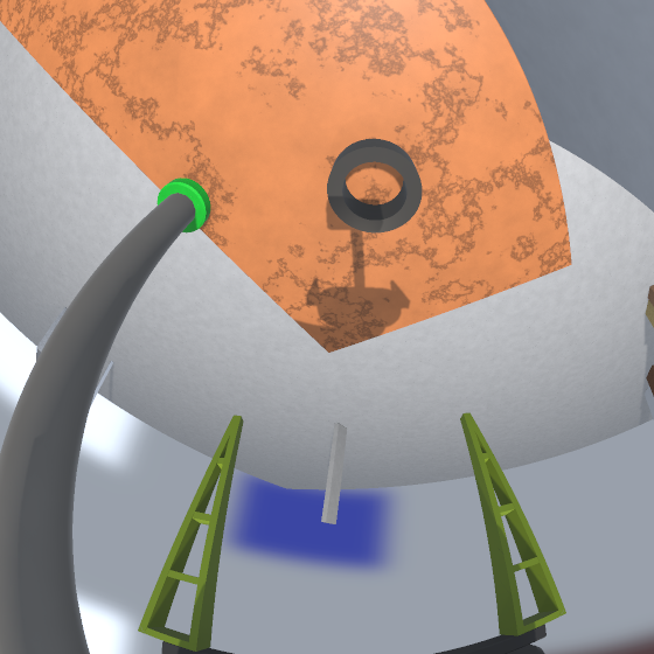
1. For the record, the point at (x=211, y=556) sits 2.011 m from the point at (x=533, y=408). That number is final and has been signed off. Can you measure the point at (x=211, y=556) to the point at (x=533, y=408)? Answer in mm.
2011 millimeters
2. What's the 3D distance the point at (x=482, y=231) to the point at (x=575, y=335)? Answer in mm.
1202 millimeters
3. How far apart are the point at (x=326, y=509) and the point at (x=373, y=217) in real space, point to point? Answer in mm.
1679 millimeters
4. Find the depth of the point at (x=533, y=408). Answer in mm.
1497 millimeters
